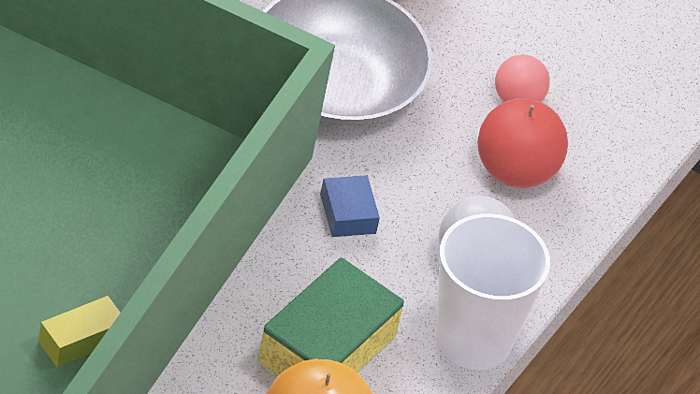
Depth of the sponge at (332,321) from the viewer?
Around 3.32 metres.
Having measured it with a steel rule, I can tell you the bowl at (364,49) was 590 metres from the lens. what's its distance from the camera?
It looks closer to 3.54 metres, so I'd double-check that 590 metres.
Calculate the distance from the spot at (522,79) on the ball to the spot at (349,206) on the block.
About 0.17 metres, straight-line.
